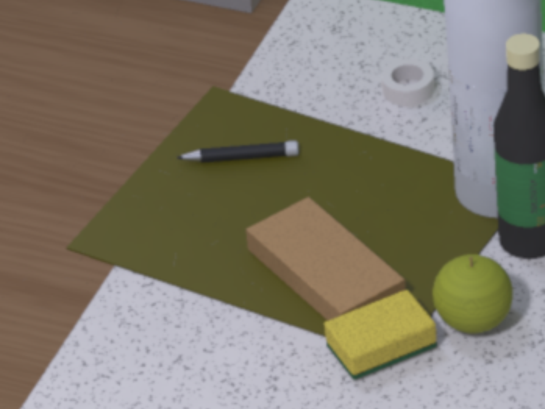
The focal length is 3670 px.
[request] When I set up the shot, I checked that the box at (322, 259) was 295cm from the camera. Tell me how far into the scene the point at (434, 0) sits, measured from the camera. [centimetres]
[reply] 344 cm
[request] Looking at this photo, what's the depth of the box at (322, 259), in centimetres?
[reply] 295 cm
